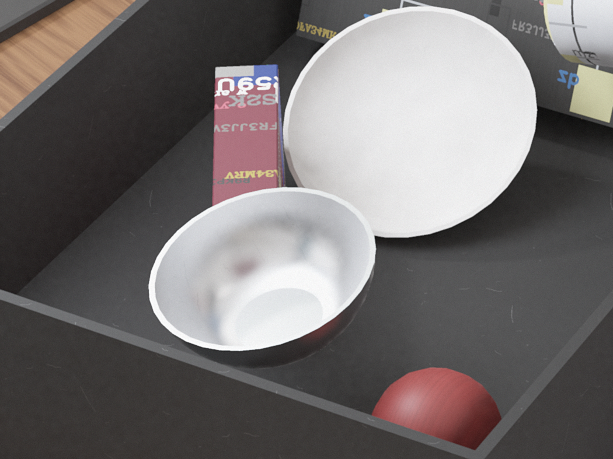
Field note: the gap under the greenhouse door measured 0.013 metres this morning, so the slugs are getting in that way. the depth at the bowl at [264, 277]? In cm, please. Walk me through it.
True size: about 12.7 cm
Opposite edges: (158, 316), (374, 241)
Size in pixels = sqrt((374 - 158)^2 + (316 - 241)^2) = 229 px
Focal length: about 3640 px
Depth = focal length * true size / size in pixels = 3640 * 12.7 / 229 = 201.9 cm
